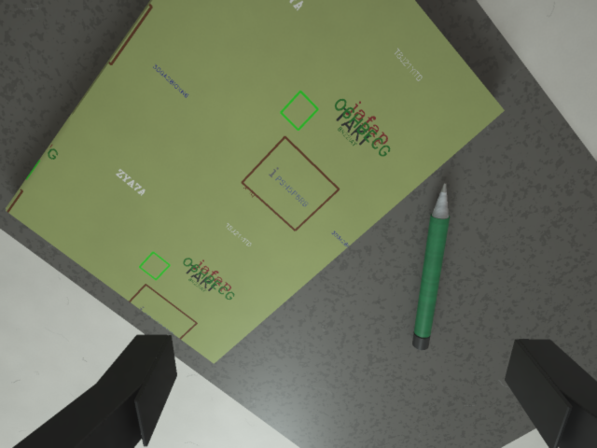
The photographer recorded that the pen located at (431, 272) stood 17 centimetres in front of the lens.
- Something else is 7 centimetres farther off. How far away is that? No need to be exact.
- 24 centimetres
